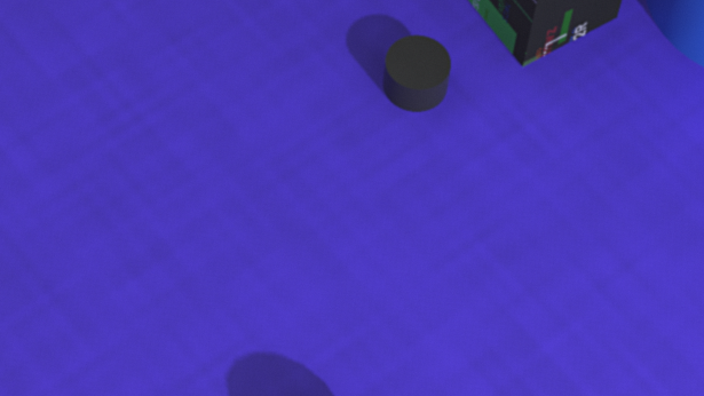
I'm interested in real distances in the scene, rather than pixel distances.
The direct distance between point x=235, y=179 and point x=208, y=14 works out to 0.06 metres.
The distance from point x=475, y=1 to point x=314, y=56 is 0.054 metres.
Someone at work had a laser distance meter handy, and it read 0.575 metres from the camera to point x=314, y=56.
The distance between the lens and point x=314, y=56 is 0.575 metres.
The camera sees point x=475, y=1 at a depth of 0.583 metres.
